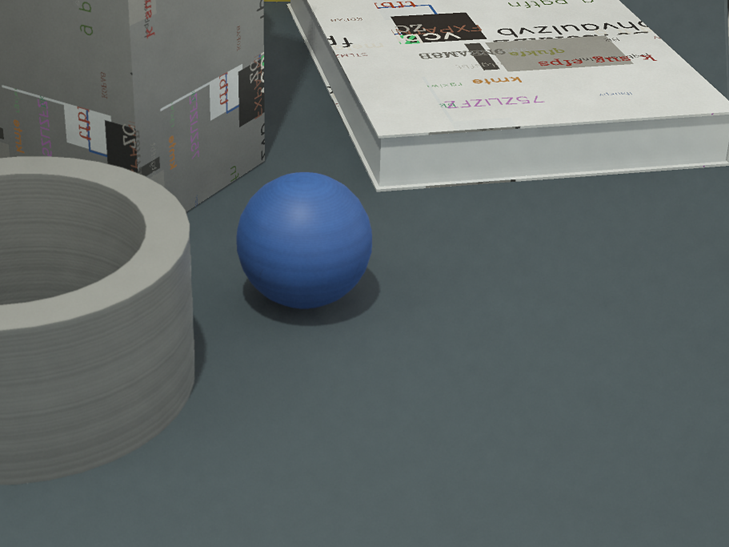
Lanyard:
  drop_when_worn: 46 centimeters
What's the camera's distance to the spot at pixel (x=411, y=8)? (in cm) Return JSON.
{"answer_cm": 63.1}
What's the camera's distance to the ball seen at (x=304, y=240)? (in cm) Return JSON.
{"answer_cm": 42.5}
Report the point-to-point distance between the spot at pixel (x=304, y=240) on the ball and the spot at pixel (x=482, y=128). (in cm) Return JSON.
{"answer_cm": 12.1}
